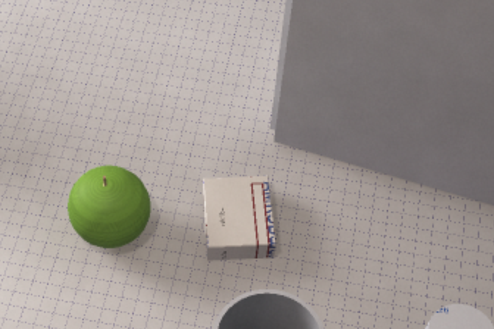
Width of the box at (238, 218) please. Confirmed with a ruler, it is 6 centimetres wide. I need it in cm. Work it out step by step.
True size ≈ 6.0 cm (your figure)
There's nothing to calculate: the width is 6.0 cm.
